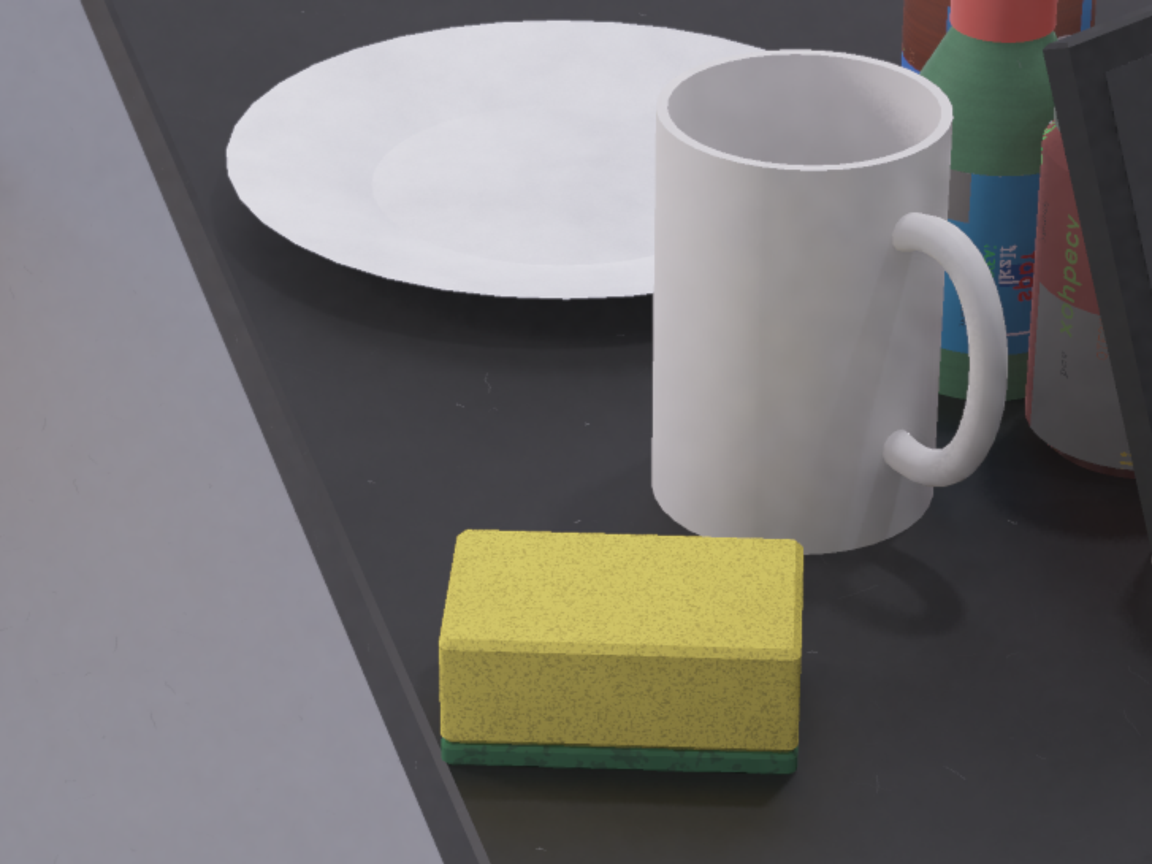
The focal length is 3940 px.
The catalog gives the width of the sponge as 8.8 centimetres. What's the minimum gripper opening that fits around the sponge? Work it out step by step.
Actual size = 8.8 cm (from the question)
So the width is 8.8 cm.
